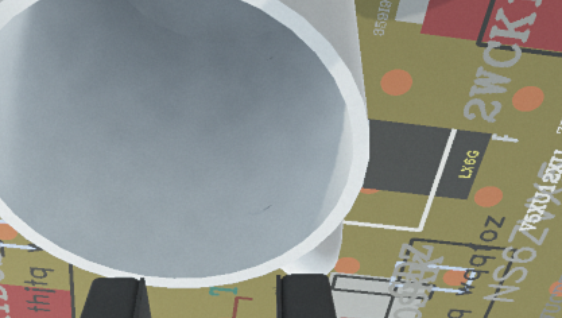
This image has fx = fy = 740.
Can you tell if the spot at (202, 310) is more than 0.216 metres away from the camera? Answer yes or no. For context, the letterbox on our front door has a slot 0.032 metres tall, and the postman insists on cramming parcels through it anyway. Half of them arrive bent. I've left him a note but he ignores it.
yes
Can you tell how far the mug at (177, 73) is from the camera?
Close to 0.217 metres.
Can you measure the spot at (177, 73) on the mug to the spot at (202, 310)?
About 0.143 metres apart.
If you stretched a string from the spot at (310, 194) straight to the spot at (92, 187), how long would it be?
Approximately 0.051 metres.
